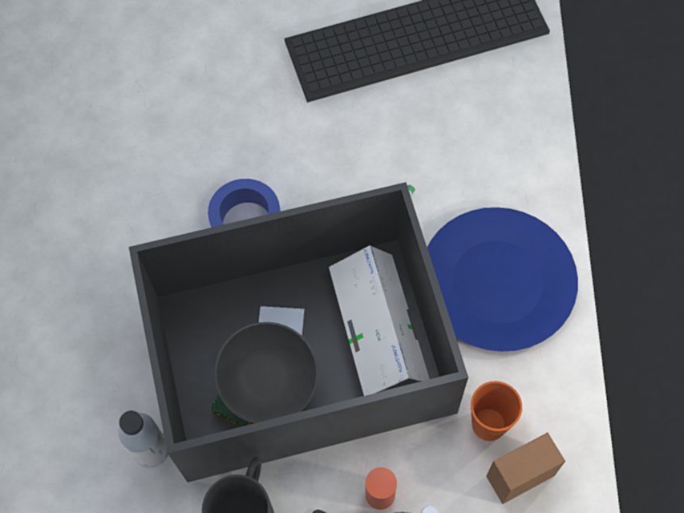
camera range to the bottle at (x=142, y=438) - 1.4 metres
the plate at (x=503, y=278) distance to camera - 1.62 metres
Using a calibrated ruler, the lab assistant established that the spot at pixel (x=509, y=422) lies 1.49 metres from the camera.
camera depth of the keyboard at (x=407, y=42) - 1.79 metres
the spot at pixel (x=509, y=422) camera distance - 1.49 metres
